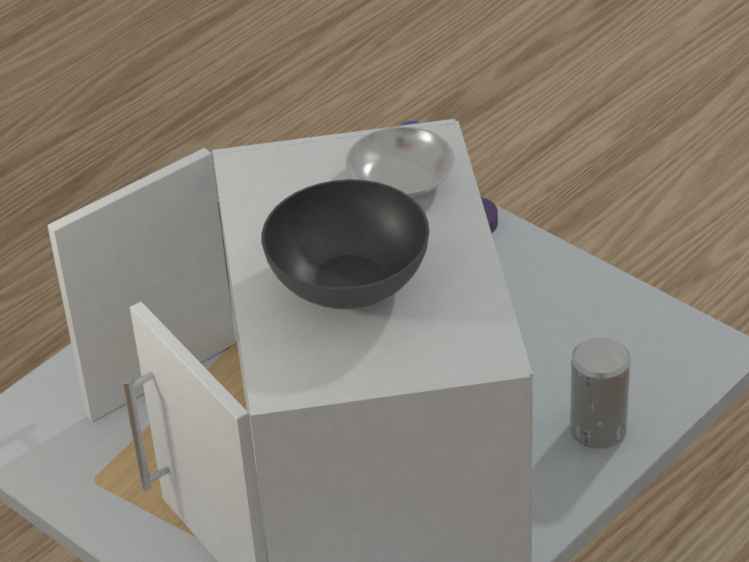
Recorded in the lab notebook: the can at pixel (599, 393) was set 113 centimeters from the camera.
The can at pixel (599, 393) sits 113 centimeters from the camera.
